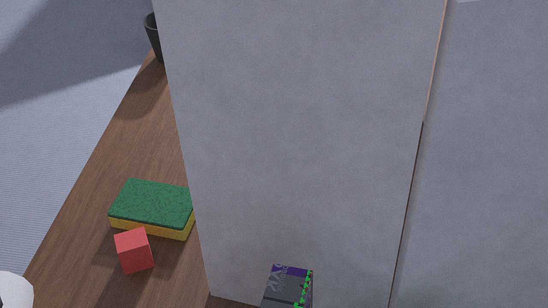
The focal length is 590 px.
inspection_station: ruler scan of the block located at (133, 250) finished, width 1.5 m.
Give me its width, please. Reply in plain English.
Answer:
Roughly 1.5 in. The 1.5 m figure must have the wrong number or unit.
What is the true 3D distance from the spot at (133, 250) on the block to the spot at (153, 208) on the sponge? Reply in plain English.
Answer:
Straight line: 3.1 in.
